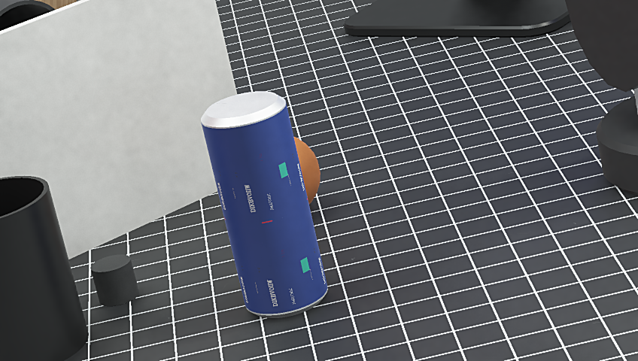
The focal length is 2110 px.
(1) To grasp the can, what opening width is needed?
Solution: About 0.05 m
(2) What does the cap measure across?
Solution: About 0.03 m
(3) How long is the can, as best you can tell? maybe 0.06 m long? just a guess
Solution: About 0.14 m
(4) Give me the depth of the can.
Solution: About 1.28 m
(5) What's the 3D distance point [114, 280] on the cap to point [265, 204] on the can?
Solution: About 0.15 m
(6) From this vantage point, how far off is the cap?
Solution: About 1.38 m
